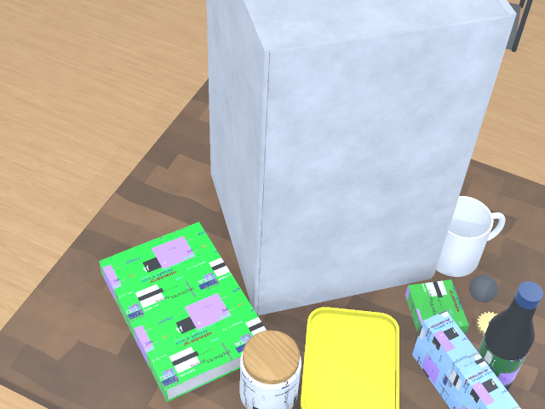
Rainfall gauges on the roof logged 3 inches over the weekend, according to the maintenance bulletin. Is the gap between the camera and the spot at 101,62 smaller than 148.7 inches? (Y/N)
Y.
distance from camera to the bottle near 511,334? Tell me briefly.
The z-distance from the camera to the bottle near 511,334 is 42.6 inches.
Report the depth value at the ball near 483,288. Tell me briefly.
The ball near 483,288 sits 50.3 inches from the camera.
